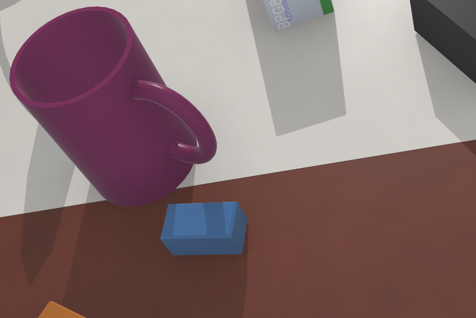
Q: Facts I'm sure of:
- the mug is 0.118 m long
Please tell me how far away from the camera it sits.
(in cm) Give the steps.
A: Real size = 11.8 cm, as given
Edges: (44, 24), (175, 188)
Size in pixels = sqrt((175 - 44)**2 + (188 - 24)**2) = 210 px
Focal length ~ 720 px
Depth = focal length * real size / size in pixels = 720 * 11.8 / 210 = 40.5 cm
